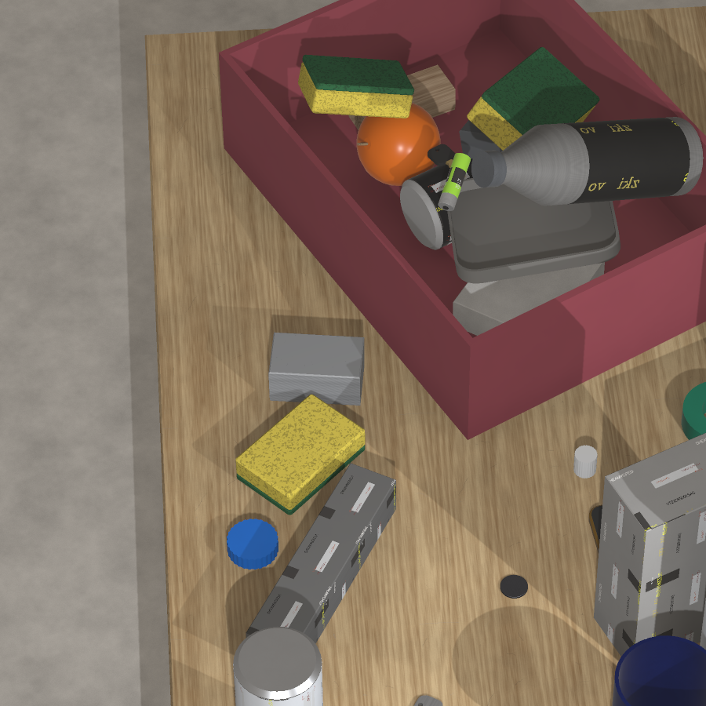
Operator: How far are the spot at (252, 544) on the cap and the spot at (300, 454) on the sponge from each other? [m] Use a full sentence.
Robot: Measured point to point, the spot at (252, 544) on the cap and the spot at (300, 454) on the sponge are 0.09 m apart.
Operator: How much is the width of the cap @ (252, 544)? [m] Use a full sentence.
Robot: The width of the cap @ (252, 544) is 0.04 m.
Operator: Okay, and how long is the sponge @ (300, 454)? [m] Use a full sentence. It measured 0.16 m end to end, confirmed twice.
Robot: The overall length of the sponge @ (300, 454) works out to 0.16 m.
